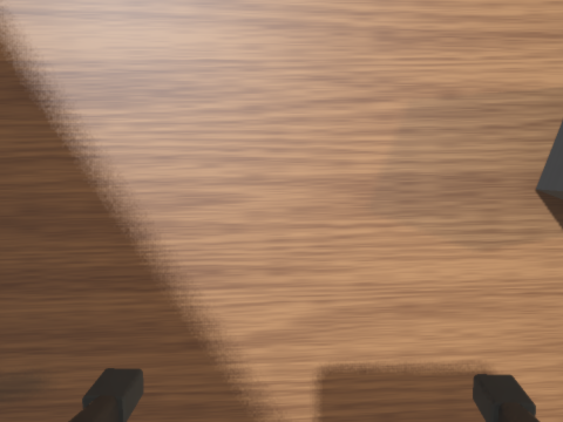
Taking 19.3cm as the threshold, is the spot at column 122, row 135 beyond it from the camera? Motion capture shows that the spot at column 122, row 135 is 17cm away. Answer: No.
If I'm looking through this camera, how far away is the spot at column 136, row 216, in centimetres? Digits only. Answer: 17.2
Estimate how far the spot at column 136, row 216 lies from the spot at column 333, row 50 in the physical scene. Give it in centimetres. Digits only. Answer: 7.3
